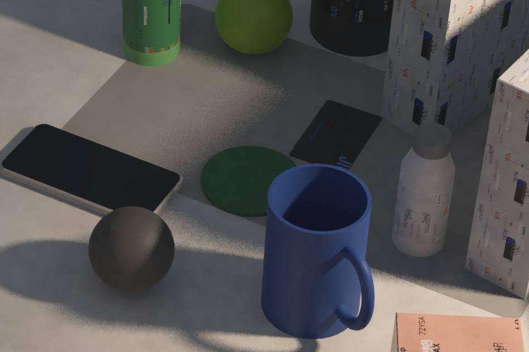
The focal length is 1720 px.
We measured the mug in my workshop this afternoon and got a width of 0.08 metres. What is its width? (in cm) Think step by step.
Physical size = 8.0 cm (as stated)
No estimate is needed, so the answer is 8.0 cm.
